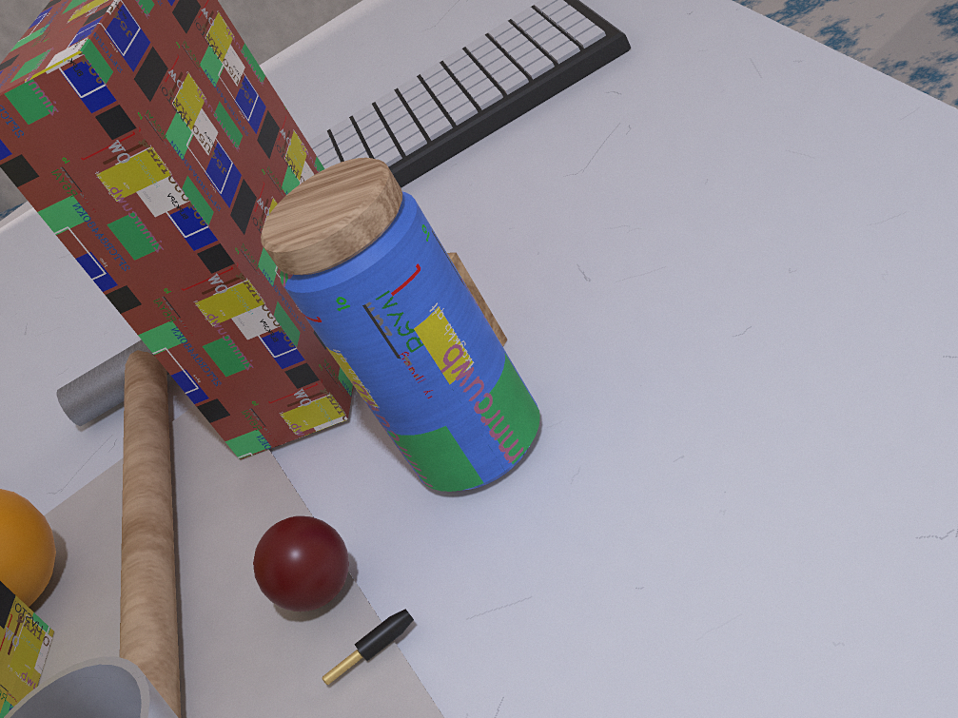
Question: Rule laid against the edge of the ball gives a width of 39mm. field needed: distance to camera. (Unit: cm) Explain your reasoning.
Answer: Physical size ≈ 3.9 cm (as stated)
Edge pixels: (253, 563), (348, 563)
Size in pixels = 348 − 253 = 95 px
Focal length ≈ 1210 px
Distance = focal length × physical size / size in pixels = 1210 × 3.9 / 95 = 49.7 cm
